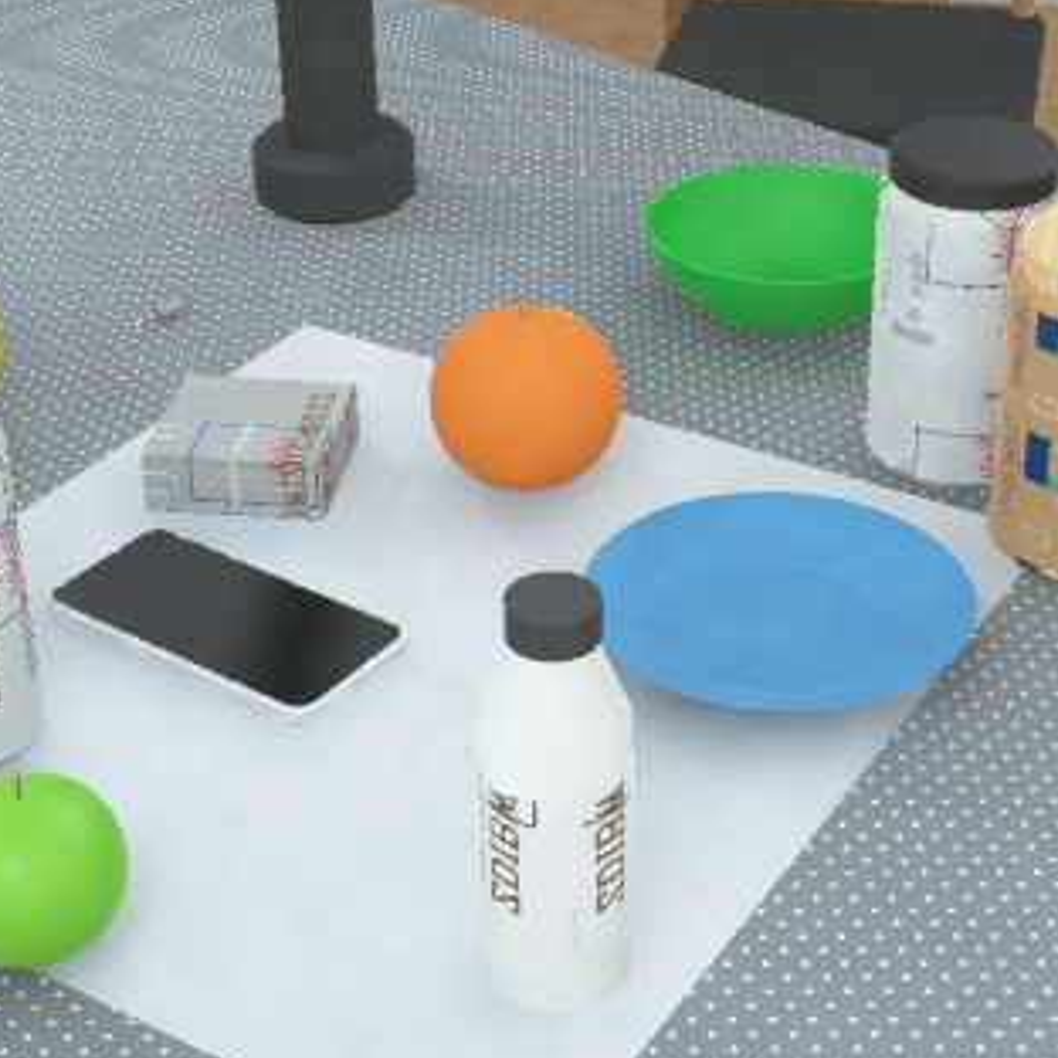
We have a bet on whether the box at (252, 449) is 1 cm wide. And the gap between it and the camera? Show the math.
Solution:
Physical size ≈ 8.6 cm
Opposite edges: (151, 440), (351, 453)
Size in pixels = √((351 − 151)² + (453 − 440)²) = 200 px
Focal length ≈ 2360 px
Depth = focal length × physical size ÷ size in pixels = 2360 × 8.6 ÷ 200 = 101.5 cm
